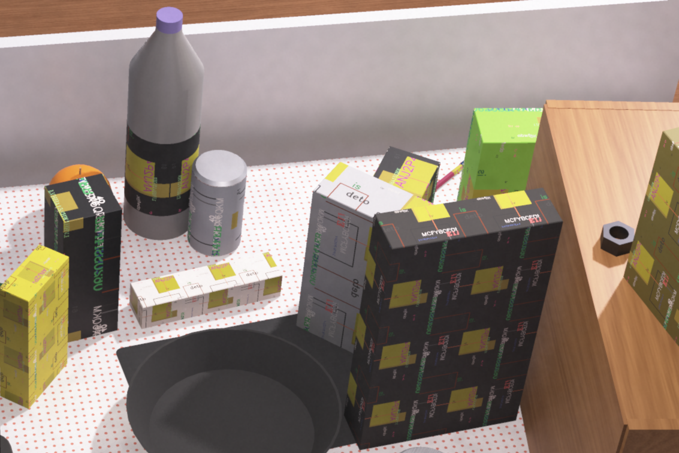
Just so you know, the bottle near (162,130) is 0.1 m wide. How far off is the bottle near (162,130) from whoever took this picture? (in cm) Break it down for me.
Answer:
True size: about 10.0 cm, as given
Edges: (127, 122), (200, 125)
Size in the image = sqrt((200 - 127)^2 + (125 - 122)^2) = 73 px
Focal length: about 2070 px
Distance from the camera = focal length * true size / size in the image = 2070 * 10.0 / 73 = 283.6 cm
